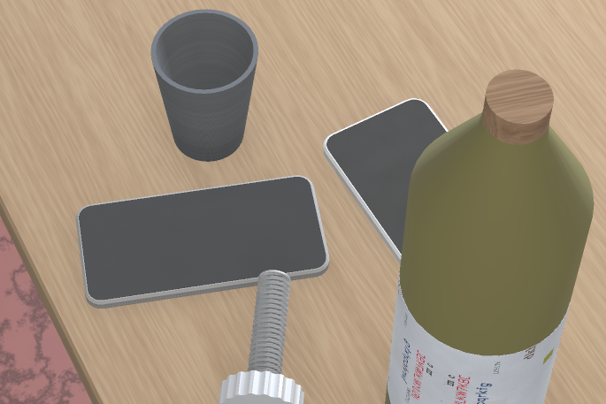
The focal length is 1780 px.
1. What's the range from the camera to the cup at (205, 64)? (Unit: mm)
1134 millimetres
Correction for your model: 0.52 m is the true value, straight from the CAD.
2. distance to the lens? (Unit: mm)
520 millimetres
